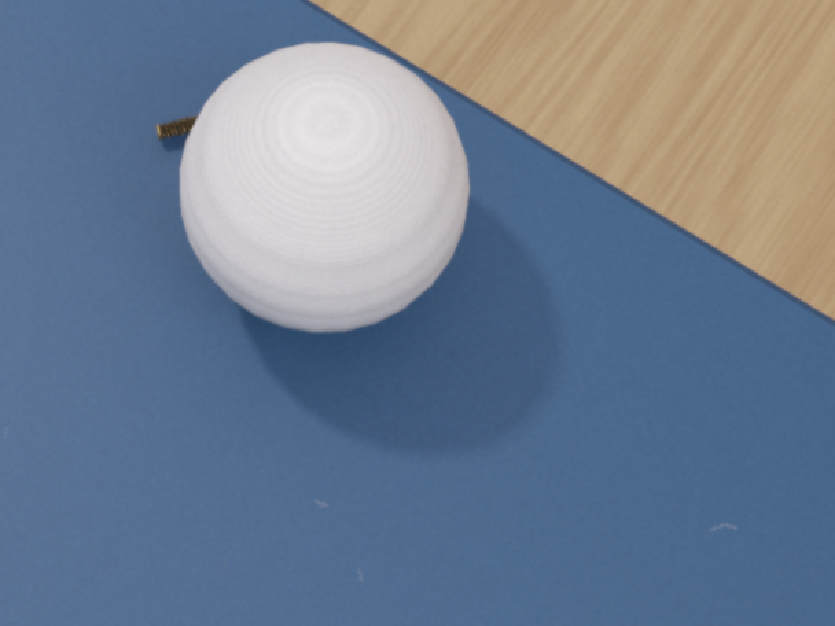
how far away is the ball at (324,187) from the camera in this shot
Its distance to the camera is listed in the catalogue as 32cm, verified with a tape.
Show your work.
Distance ≈ 32.0 cm (as stated)
So the depth is 32.0 cm.
